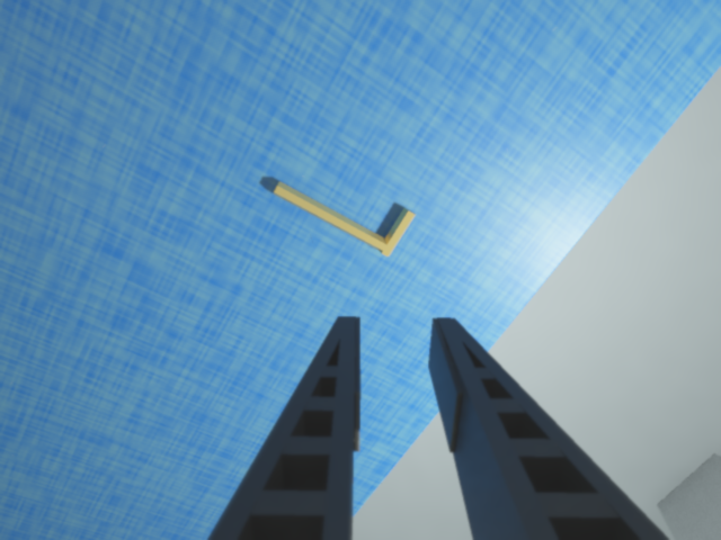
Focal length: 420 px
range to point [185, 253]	27.2 centimeters
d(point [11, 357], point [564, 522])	35.7 centimeters
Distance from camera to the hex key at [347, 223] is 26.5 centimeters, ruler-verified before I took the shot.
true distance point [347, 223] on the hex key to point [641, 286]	134.9 centimeters
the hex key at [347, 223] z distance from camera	26.5 centimeters
